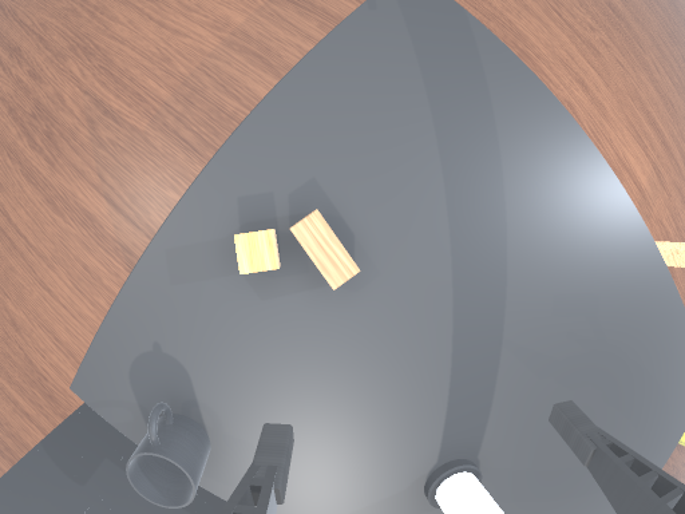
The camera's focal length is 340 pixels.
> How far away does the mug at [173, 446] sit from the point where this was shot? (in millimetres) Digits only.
304
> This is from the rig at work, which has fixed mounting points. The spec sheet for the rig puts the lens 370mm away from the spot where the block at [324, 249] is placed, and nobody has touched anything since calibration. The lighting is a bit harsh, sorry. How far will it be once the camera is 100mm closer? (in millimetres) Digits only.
270
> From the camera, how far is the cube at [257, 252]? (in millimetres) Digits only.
357
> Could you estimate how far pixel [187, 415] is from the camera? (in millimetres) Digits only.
397
